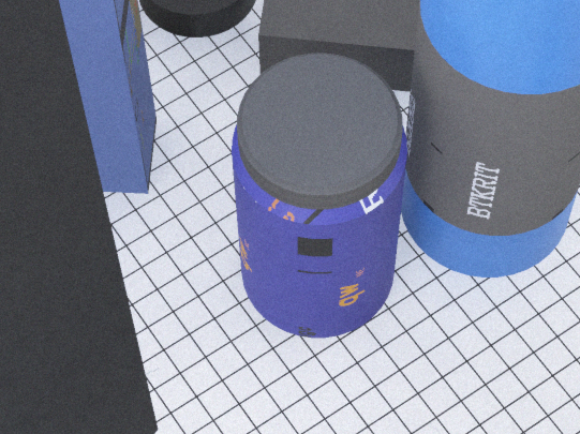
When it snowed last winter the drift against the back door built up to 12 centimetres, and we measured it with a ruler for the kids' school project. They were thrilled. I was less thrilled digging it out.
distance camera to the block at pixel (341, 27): 72.7 centimetres
